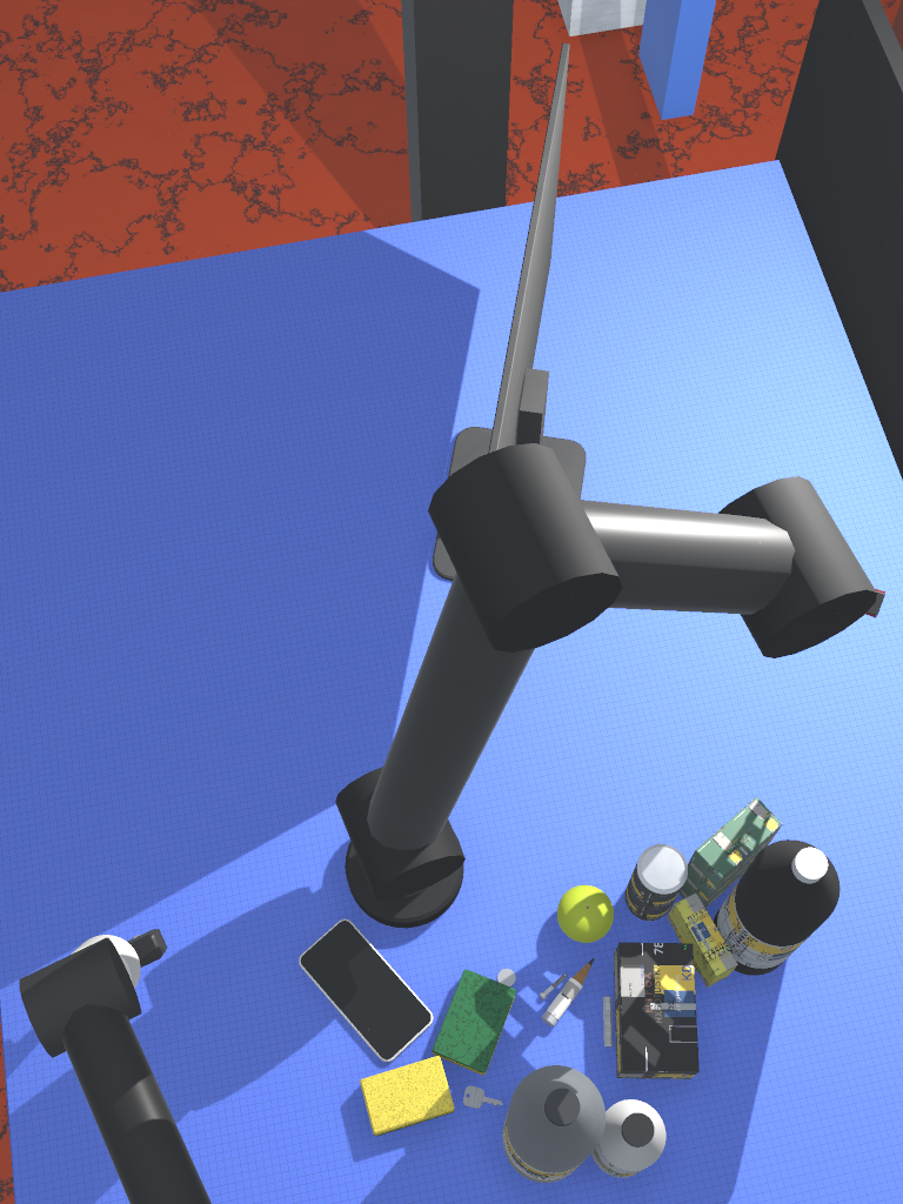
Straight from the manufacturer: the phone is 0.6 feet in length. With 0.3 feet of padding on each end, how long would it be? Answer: That would be 1.2 feet.
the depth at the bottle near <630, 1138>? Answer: Depth: 5.6 feet.
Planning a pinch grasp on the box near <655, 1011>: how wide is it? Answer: 0.3 feet wide.
